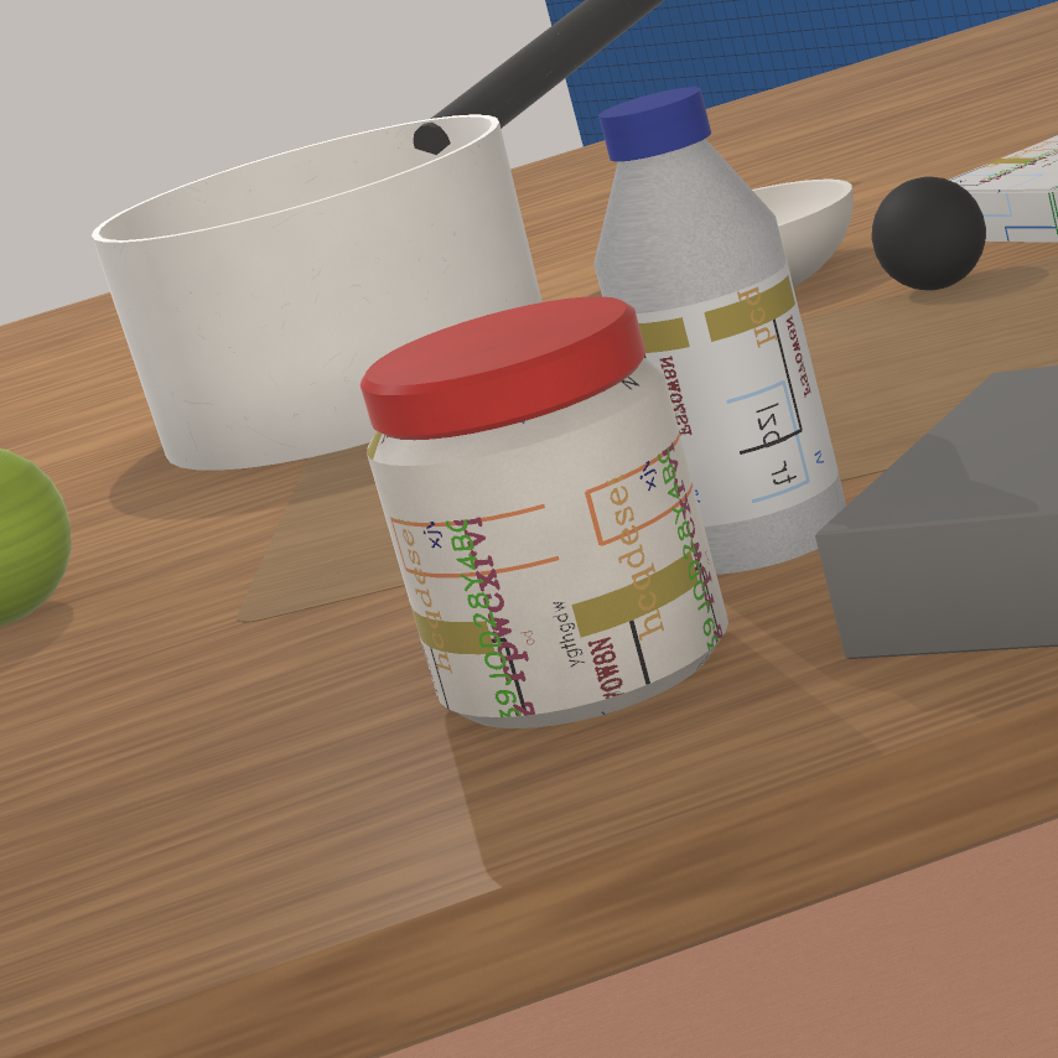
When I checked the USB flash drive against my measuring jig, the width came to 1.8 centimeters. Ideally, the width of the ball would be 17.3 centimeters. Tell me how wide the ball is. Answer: roughly 4.2 centimeters
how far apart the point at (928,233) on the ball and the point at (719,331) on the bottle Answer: roughly 28.8 centimeters
